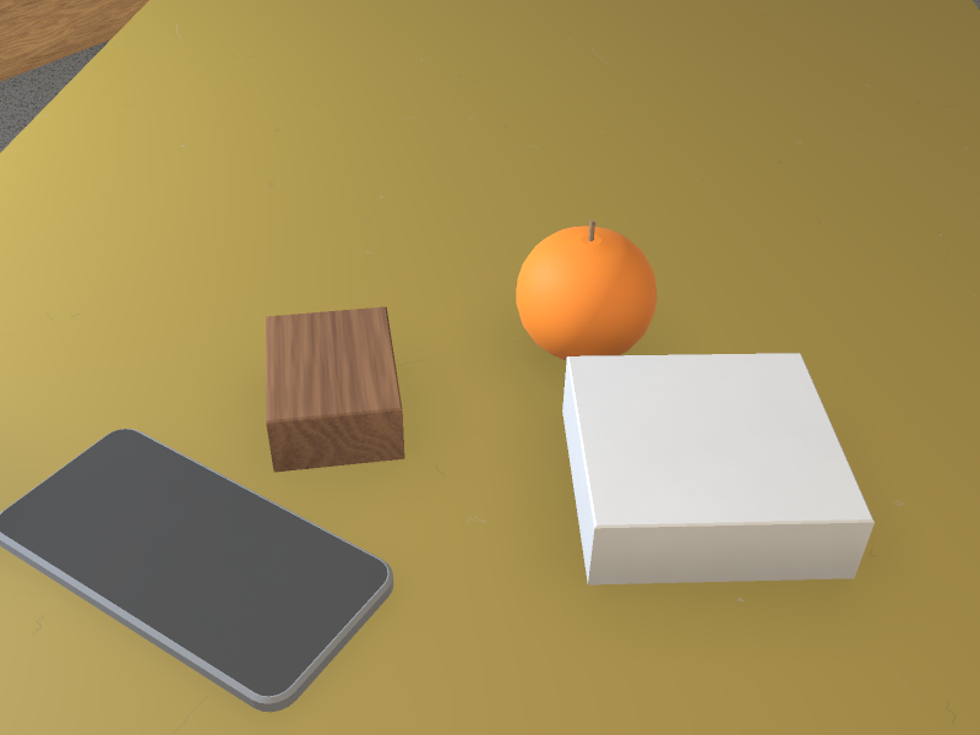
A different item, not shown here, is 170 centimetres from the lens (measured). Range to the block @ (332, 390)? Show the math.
True span ≈ 5.6 cm
Edge pixels: (265, 394), (397, 381)
Span in pixels = √((397 - 265)² + (394 - 381)²) = 133 px
Focal length ≈ 1050 px
Distance from the camera = focal length · true span / span in pixels = 1050 · 5.6 / 133 = 44.2 cm
